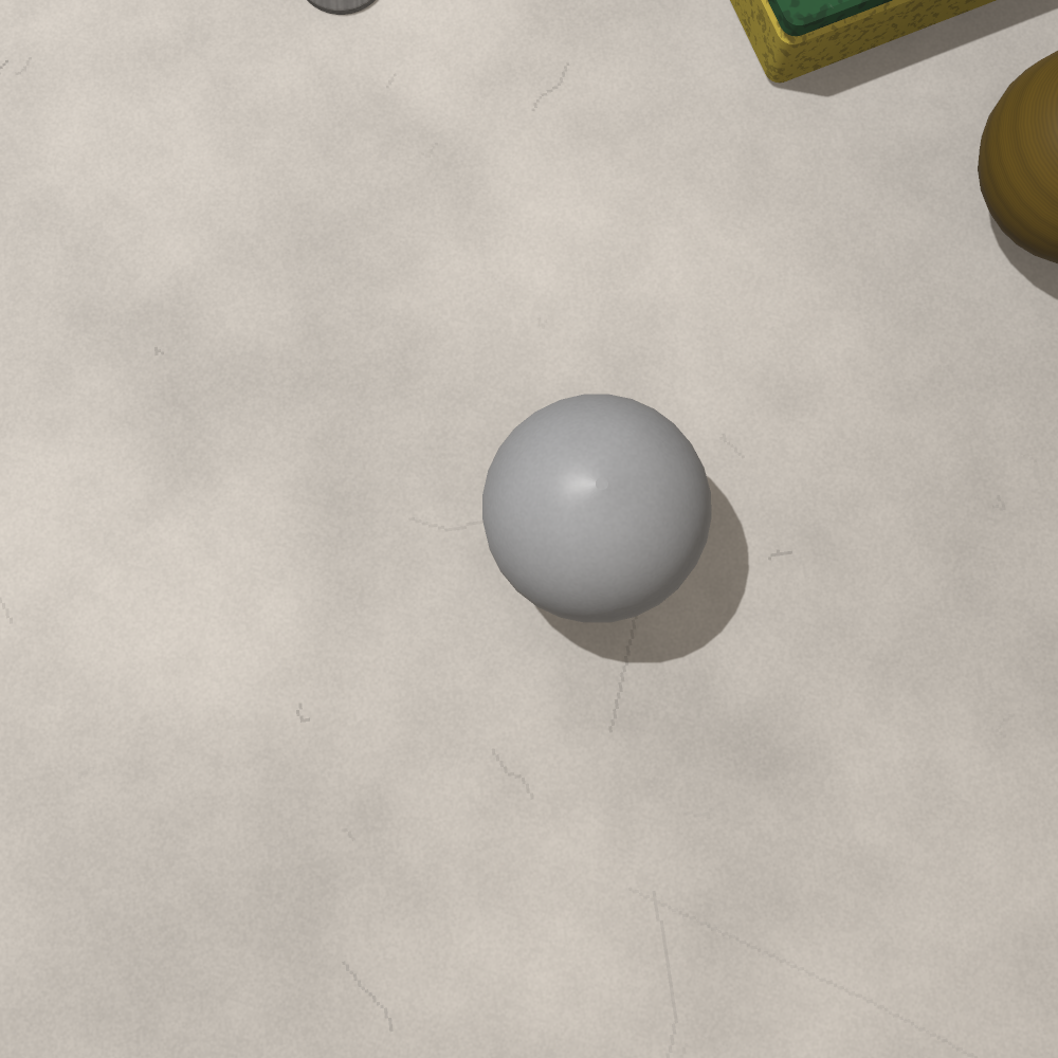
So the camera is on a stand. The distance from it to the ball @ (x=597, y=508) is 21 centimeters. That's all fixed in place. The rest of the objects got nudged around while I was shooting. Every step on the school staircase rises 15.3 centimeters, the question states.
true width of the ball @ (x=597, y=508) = 3.7 centimeters
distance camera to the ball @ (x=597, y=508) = 21 centimeters
